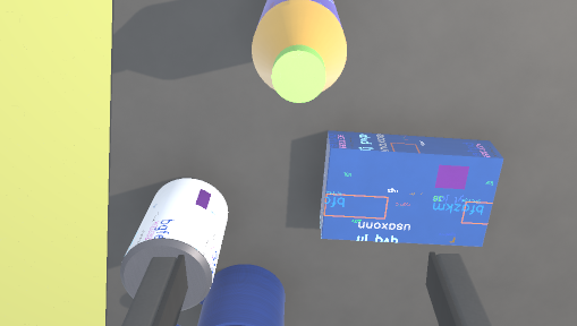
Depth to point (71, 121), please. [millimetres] 1171 millimeters.
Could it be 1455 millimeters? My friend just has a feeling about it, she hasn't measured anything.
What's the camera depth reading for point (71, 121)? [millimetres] 1171 millimeters.
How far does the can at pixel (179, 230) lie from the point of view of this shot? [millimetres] 443 millimeters.
